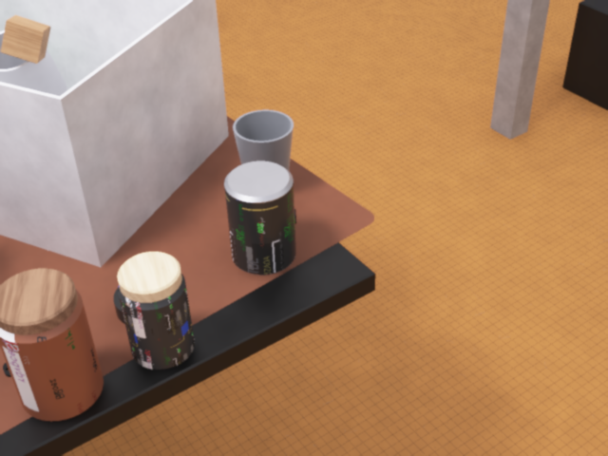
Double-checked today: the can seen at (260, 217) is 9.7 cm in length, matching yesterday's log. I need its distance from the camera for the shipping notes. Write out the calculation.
Physical size ≈ 9.7 cm (your figure)
Opposite edges: (257, 161), (262, 274)
Size in pixels = √((262 - 257)² + (274 - 161)²) = 113 px
Focal length ≈ 830 px
Depth = focal length · physical size / size in pixels = 830 · 9.7 / 113 = 71.2 cm
